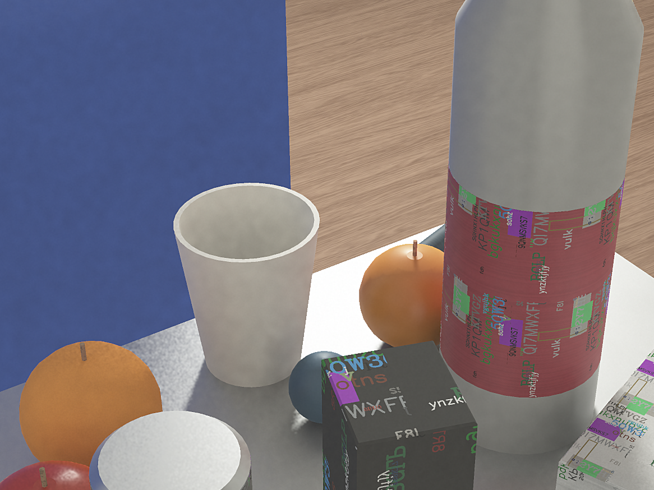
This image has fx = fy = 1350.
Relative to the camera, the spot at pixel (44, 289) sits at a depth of 118.9 cm.
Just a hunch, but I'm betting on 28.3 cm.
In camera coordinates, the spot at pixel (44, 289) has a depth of 118.9 cm.
